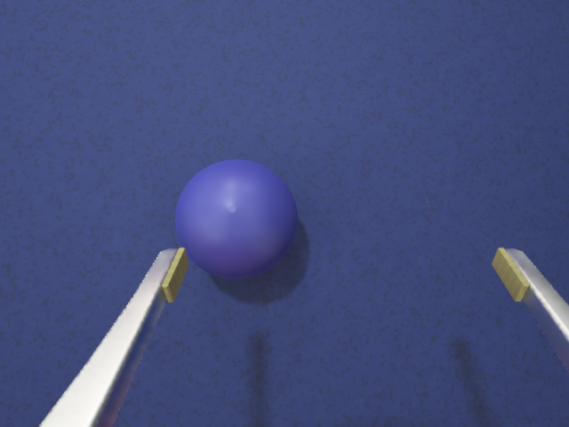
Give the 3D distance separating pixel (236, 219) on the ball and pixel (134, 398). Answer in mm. About 114 mm
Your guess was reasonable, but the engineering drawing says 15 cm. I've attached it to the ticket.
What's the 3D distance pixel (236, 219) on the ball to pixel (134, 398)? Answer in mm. 150 mm
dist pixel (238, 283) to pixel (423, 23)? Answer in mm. About 270 mm
